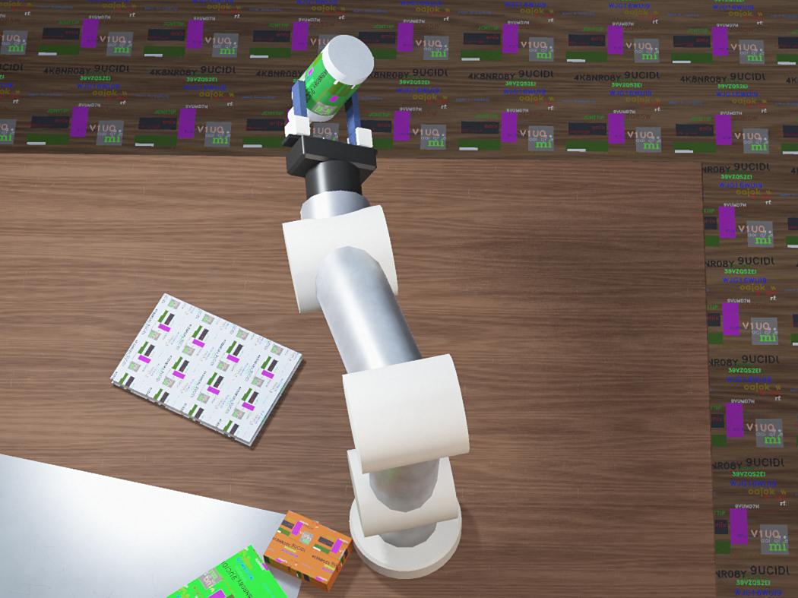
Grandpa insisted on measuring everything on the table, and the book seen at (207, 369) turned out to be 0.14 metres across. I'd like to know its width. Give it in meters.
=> 0.14
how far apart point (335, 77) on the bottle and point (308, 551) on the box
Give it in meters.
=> 0.59
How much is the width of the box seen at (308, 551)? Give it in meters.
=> 0.09
